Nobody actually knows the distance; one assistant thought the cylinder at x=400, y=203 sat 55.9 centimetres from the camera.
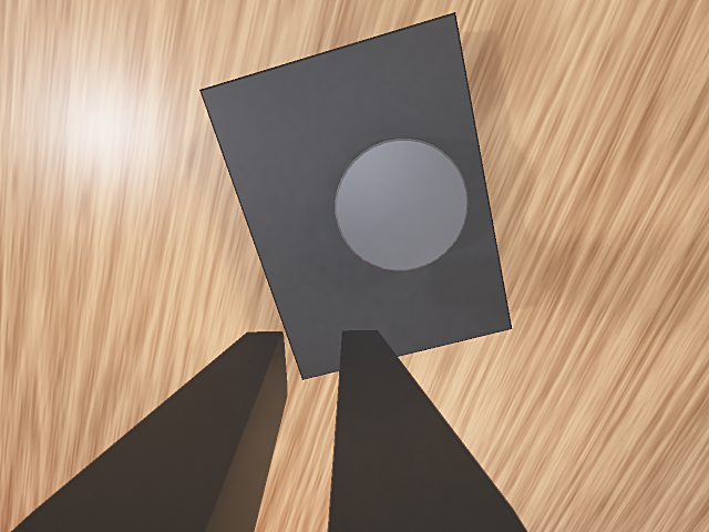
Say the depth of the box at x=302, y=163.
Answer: 15.1 centimetres
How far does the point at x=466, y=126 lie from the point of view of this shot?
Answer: 14.8 centimetres
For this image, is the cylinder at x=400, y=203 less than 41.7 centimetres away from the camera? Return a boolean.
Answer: true
